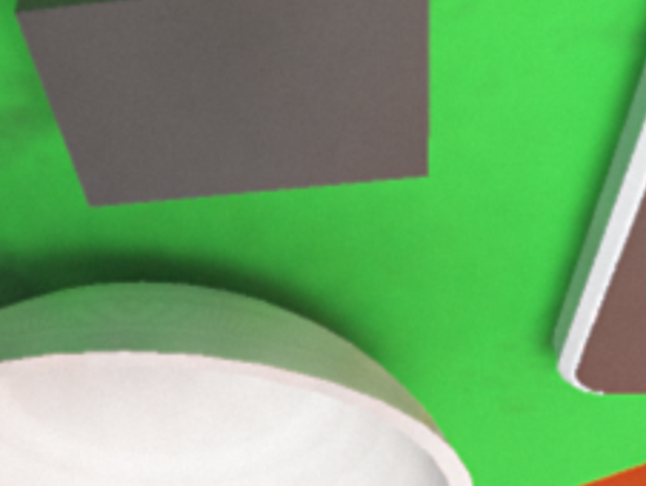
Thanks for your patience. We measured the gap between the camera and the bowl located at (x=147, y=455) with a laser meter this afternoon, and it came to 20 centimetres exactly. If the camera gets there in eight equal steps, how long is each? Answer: 2.5 centimetres
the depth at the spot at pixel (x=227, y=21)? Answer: 9.7 centimetres
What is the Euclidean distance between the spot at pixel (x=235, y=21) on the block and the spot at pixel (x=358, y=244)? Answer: 6.5 centimetres
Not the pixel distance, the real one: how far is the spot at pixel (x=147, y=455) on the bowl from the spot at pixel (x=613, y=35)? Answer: 11.5 centimetres
